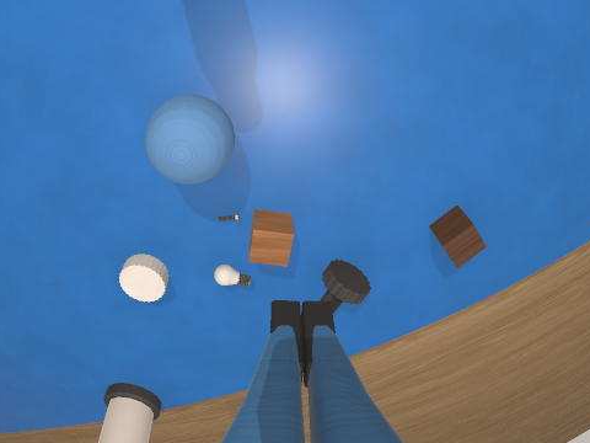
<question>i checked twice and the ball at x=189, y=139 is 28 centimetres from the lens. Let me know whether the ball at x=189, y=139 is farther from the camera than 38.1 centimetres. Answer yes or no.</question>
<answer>no</answer>
